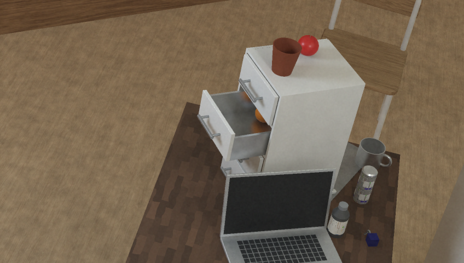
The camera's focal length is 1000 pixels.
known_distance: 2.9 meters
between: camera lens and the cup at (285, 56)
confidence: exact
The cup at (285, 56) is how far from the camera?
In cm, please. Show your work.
Depth ~ 290.0 cm (given)
So the depth is 290.0 cm.
